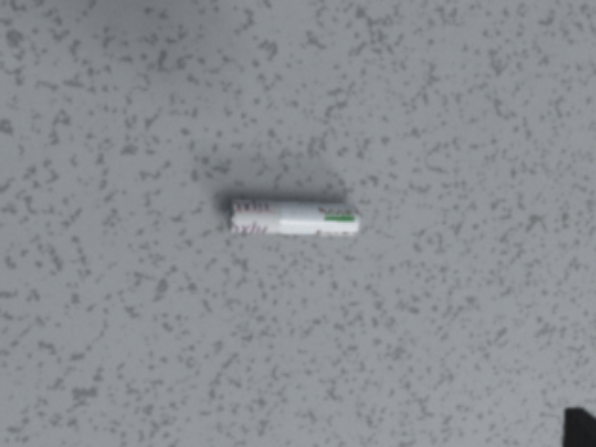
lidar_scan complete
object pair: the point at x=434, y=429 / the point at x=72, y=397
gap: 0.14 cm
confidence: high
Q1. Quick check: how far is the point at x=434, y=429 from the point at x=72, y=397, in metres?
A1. About 0.14 metres, going by the photo. Is 0.14 cm a typo?

